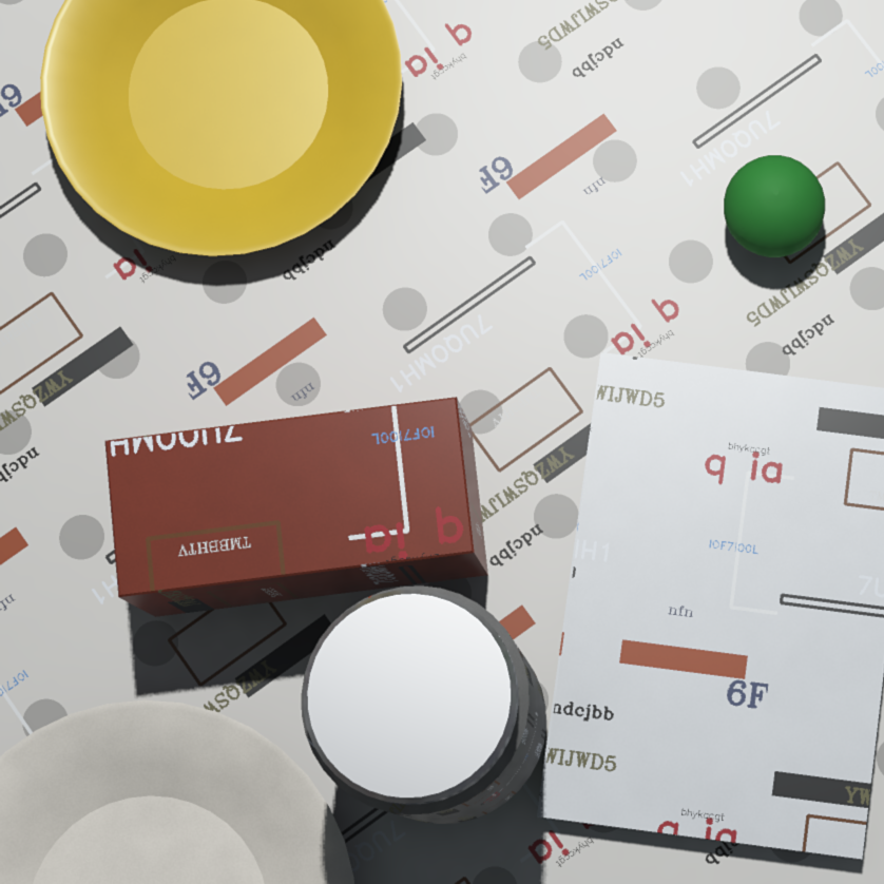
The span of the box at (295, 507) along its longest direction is 14.2 cm.
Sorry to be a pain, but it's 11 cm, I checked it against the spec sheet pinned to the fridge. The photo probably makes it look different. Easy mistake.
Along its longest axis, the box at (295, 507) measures 11 cm.
